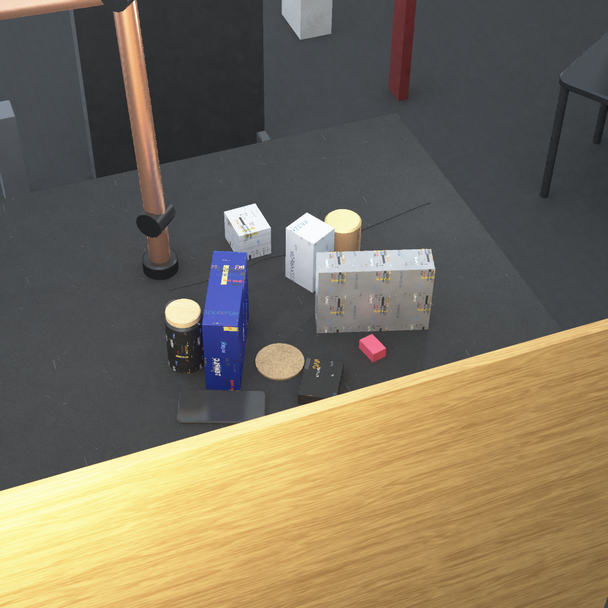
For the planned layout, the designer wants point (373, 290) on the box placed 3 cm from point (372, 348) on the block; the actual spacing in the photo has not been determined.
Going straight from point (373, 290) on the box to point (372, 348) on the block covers 11 cm.
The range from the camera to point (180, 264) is 243 cm.
